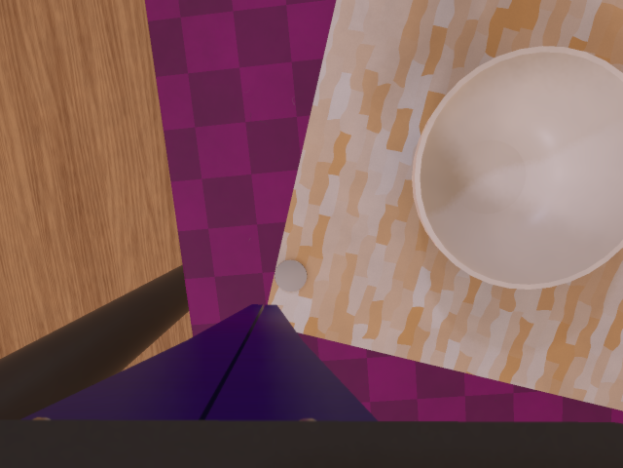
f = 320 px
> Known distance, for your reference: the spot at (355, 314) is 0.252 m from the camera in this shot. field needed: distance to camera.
0.252 m
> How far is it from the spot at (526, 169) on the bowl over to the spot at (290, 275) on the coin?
0.186 m
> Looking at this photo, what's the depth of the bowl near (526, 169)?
0.23 m
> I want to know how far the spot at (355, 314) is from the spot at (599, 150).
0.191 m
